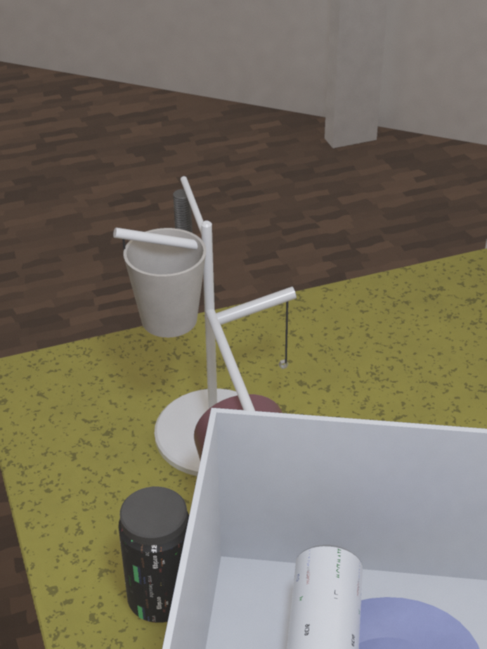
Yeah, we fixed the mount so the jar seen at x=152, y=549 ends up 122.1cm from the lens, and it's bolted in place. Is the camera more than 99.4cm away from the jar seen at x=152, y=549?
yes
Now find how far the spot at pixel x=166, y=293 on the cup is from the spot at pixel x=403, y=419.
approx. 47cm
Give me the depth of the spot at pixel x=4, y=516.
approx. 283.2cm
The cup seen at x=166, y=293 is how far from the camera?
approx. 129.5cm
